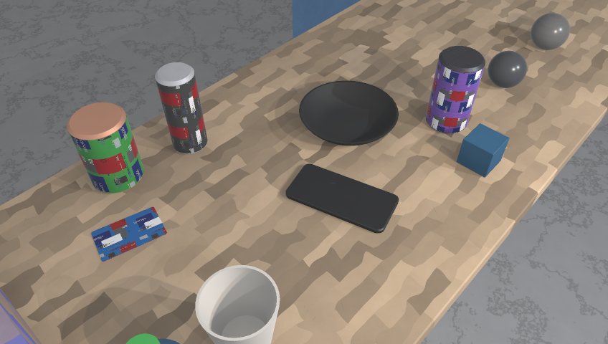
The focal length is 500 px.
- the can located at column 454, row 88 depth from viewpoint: 0.728 m
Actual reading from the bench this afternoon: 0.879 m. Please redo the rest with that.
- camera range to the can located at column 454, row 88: 0.879 m
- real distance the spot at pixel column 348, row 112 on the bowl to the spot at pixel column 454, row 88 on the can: 0.212 m
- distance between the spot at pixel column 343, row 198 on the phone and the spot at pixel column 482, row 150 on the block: 0.25 m
